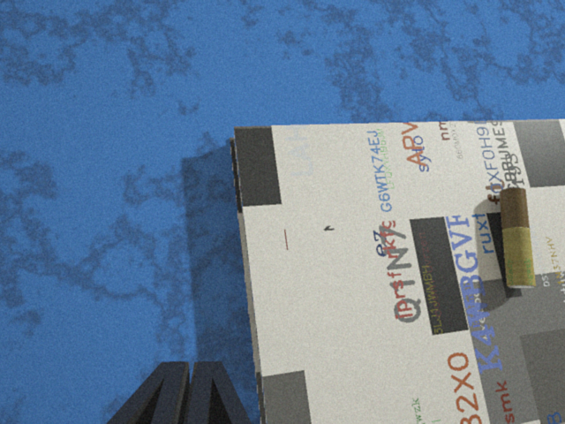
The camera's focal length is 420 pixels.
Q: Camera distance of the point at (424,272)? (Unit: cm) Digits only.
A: 18.4
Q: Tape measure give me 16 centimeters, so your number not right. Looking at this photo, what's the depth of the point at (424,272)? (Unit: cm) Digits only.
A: 16
